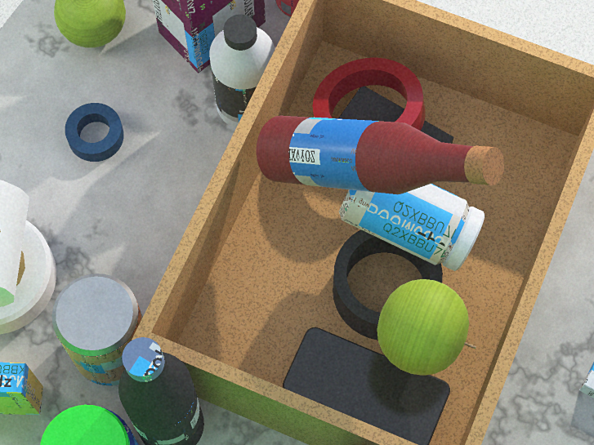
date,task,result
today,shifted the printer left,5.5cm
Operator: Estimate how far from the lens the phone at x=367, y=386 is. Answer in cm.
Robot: 117.2
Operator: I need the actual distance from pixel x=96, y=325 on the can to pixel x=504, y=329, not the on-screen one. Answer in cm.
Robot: 37.6
